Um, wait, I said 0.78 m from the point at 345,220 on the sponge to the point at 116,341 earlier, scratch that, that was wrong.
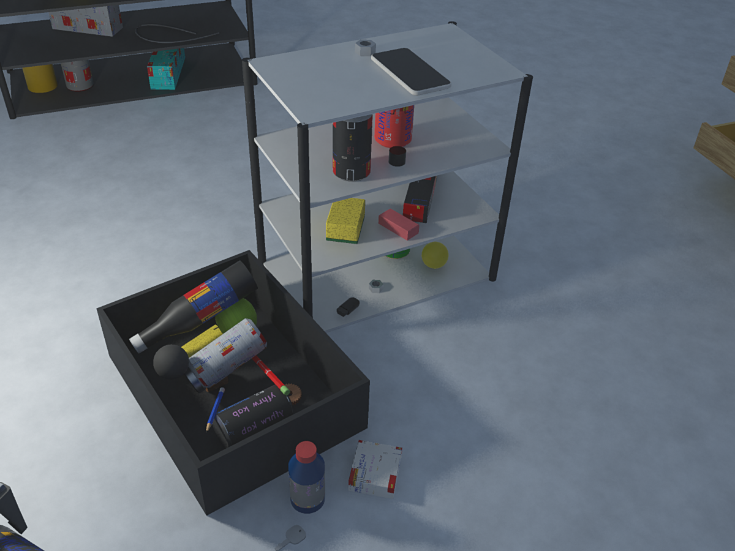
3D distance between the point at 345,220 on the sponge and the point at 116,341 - 0.46 m
